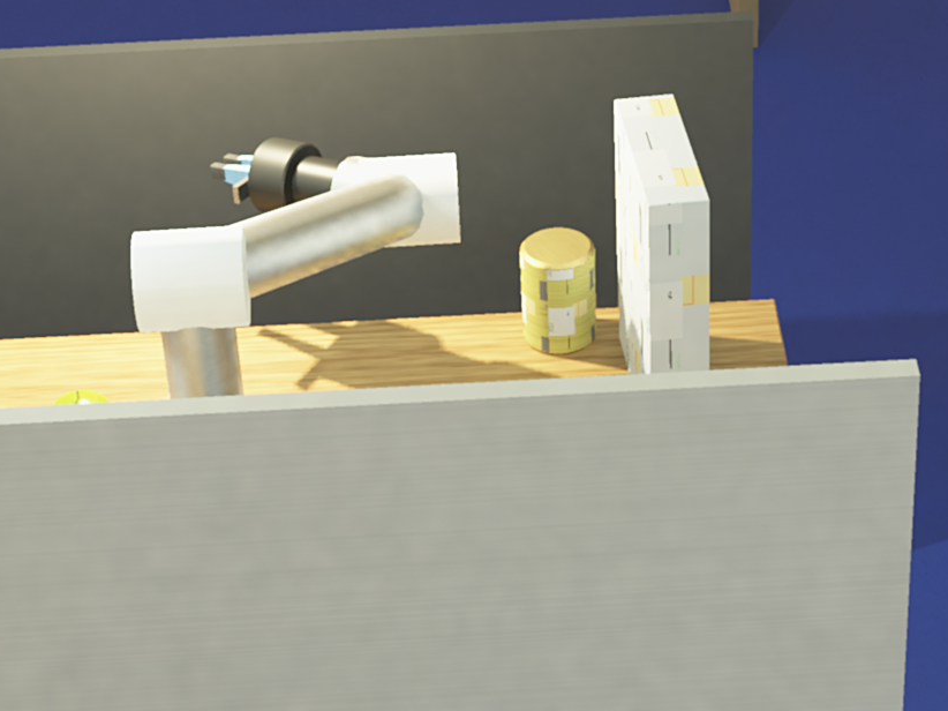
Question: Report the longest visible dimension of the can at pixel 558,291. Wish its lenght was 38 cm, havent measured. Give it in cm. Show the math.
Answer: Distance ~ 295.1 cm
Opposite edges: (556, 228), (560, 353)
Size in the image = sqrt((560 - 556)**2 + (353 - 228)**2) = 125 px
Focal length ~ 2930 px
Actual size = distance * size in the image / focal length = 295.1 * 125 / 2930 = 12.6 cm
